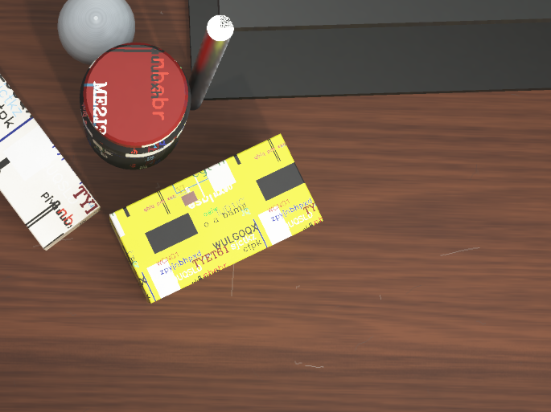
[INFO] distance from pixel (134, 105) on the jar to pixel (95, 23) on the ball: 0.106 meters
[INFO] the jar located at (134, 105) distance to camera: 0.802 meters
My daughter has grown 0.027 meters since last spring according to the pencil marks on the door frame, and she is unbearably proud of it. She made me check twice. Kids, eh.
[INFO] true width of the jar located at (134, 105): 0.07 meters
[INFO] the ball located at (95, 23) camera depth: 0.885 meters
